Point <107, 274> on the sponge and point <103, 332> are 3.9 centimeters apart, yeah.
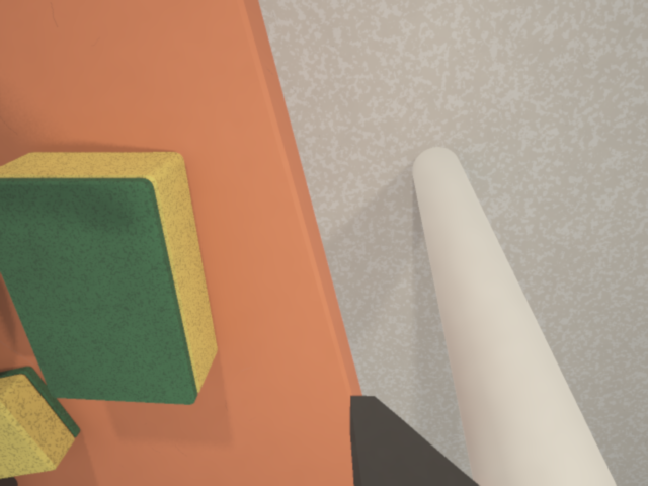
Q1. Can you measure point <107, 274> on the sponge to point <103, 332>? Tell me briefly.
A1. The Euclidean distance from point <107, 274> on the sponge to point <103, 332> measures 3.9 centimeters.

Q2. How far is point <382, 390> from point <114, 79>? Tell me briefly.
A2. Point <382, 390> and point <114, 79> are 135 centimeters apart.

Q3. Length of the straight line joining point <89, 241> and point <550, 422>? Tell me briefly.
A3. As the crow flies, point <89, 241> to point <550, 422> is 37.5 centimeters.

